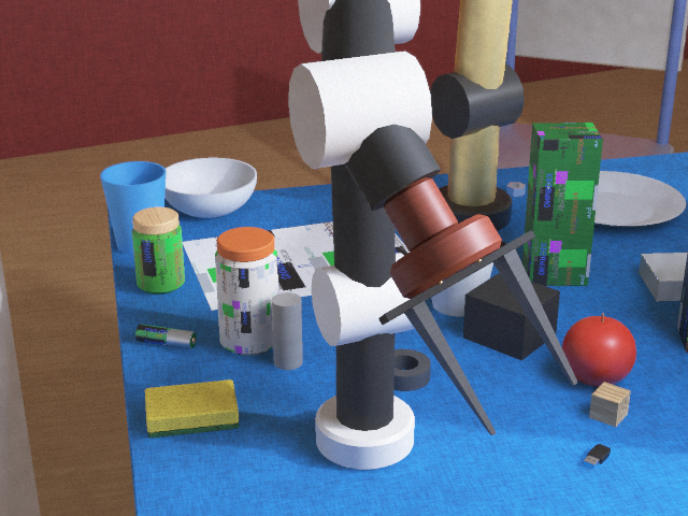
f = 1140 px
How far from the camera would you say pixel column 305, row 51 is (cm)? About 417.4 cm.
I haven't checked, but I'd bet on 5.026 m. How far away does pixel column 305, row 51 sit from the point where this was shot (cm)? About 417.4 cm.
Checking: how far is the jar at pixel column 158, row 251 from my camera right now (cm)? About 144.2 cm.
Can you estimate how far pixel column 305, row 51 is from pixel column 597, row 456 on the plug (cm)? About 319.8 cm.
